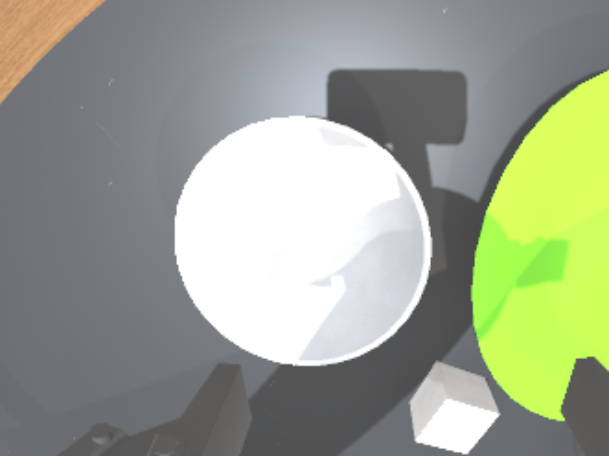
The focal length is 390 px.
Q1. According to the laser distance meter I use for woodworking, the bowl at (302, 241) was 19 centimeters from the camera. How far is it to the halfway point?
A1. It works out to 9.5 centimeters.

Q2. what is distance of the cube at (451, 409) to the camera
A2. The camera is 17.2 centimeters from the cube at (451, 409).

